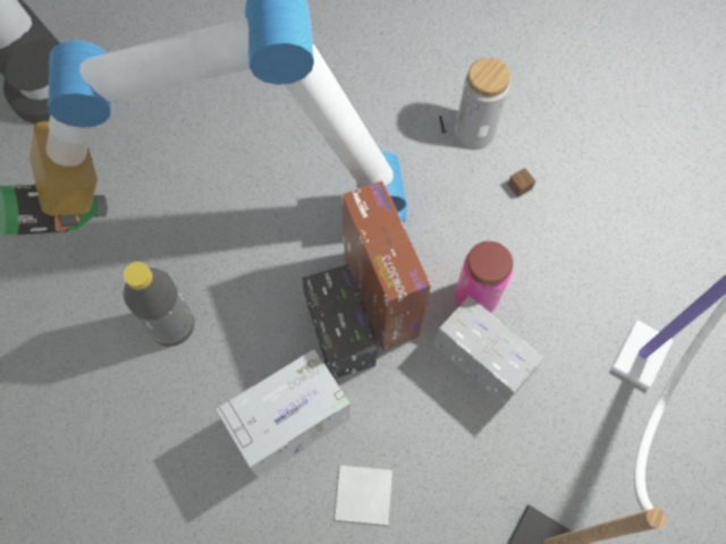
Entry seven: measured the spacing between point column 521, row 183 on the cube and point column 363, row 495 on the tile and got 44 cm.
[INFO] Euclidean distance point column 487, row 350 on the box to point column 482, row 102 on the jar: 30.7 cm
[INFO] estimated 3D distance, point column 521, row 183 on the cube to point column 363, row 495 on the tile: 44 cm
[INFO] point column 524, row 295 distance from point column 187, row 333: 41.7 cm
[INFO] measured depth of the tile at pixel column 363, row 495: 86.5 cm
